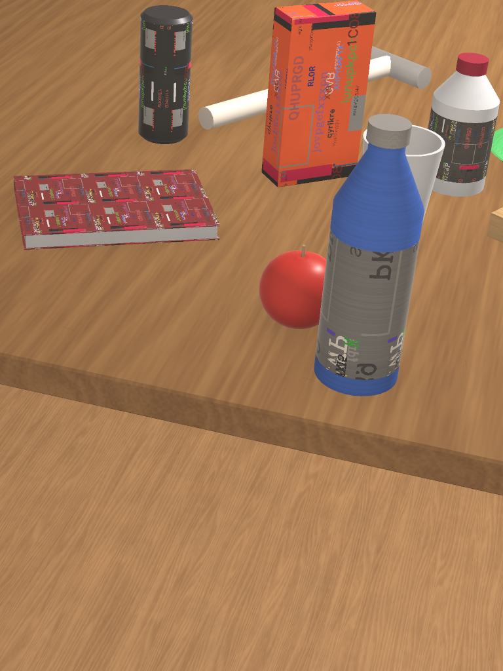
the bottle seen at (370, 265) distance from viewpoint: 85.3 cm
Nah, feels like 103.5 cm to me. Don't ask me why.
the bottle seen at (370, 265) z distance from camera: 85.3 cm
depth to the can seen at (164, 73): 123.3 cm
